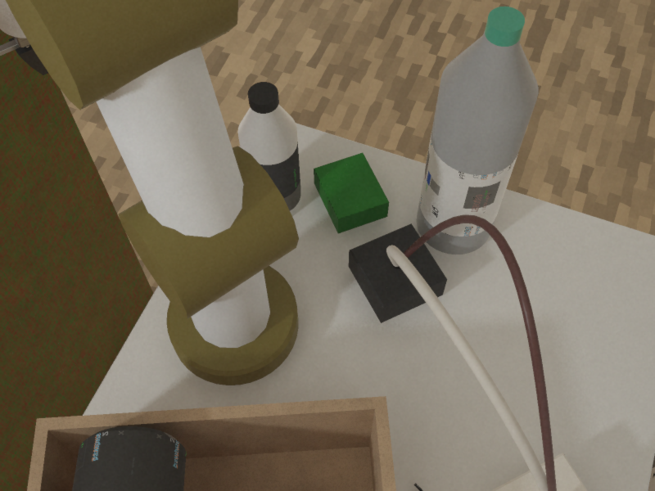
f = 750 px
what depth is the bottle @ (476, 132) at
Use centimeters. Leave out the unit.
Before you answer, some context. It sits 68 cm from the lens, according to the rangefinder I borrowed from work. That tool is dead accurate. 68
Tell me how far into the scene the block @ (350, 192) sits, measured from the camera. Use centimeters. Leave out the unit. 87.2
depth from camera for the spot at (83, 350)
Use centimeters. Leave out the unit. 150.5
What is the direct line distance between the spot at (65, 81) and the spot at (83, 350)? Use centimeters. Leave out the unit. 113.3
